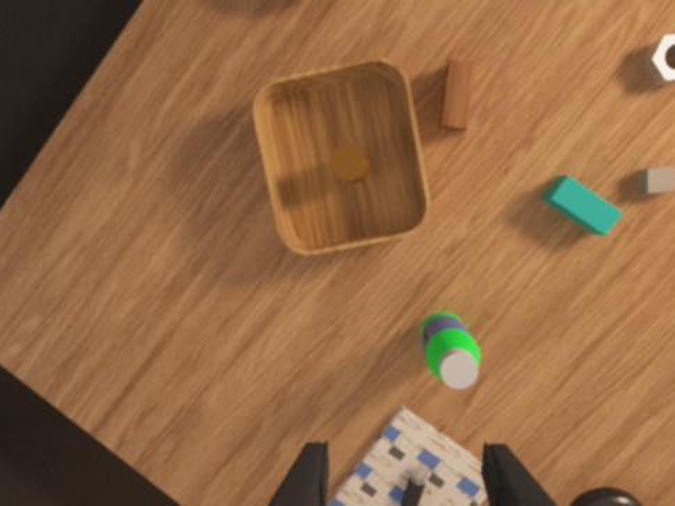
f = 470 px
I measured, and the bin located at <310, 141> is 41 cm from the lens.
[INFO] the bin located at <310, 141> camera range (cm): 41
